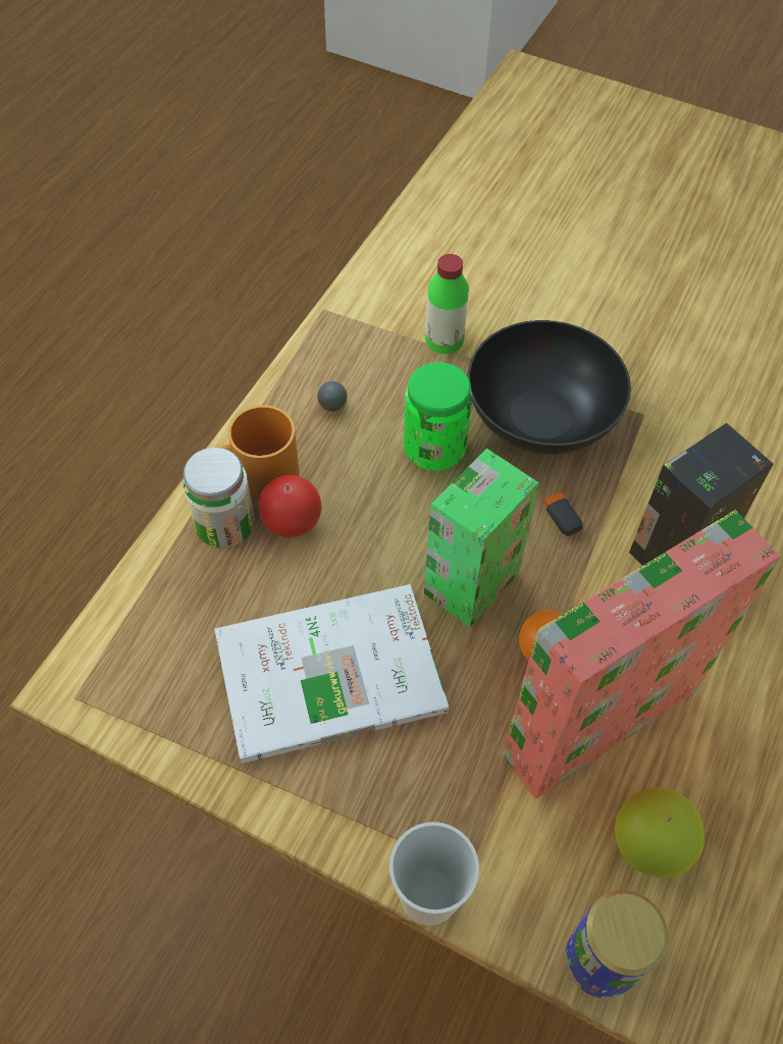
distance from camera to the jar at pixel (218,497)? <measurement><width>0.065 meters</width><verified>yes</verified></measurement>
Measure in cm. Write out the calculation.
True size ≈ 6.5 cm (your figure)
Opposite edges: (189, 505), (249, 489)
Size in pixels = sqrt((249 - 189)^2 + (505 - 489)^2) = 62 px
Focal length ≈ 1050 px
Depth = focal length * true size / size in pixels = 1050 * 6.5 / 62 = 110.1 cm
